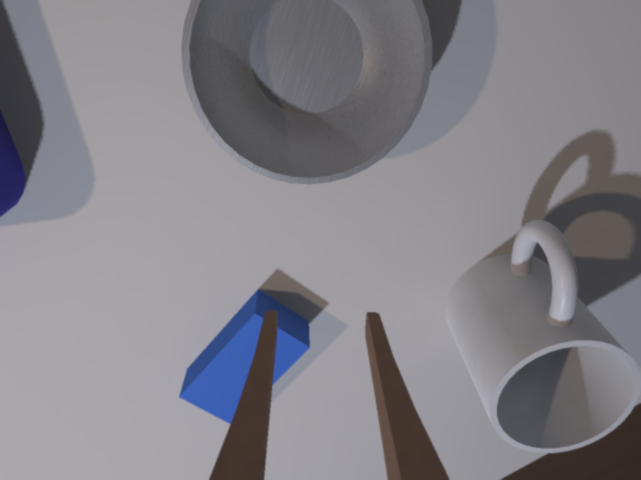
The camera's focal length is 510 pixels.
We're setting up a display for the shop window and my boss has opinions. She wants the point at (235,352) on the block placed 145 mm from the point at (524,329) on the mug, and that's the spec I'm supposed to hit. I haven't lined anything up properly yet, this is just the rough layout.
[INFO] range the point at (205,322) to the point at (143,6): 164 mm
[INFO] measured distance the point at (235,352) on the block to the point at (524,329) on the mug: 144 mm
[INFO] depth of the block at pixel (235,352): 269 mm
